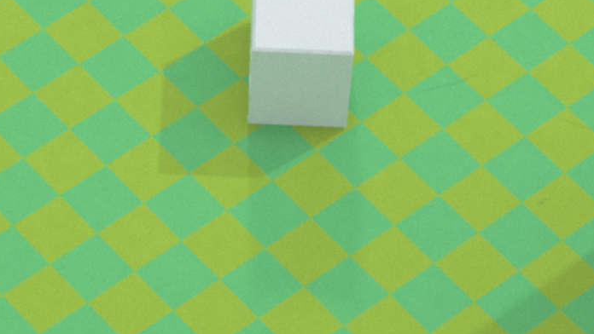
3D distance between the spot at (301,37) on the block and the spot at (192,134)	5.4 centimetres
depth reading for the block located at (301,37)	109.6 centimetres
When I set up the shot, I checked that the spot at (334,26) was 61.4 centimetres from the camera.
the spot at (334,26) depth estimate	61.4 centimetres
